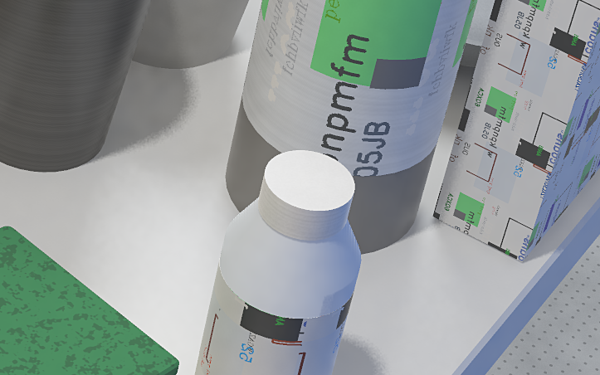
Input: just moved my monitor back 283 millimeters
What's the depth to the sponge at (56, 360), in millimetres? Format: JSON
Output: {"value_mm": 843}
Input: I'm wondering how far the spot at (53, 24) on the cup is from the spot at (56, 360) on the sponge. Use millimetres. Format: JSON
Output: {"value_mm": 130}
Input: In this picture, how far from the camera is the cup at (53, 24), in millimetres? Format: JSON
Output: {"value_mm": 903}
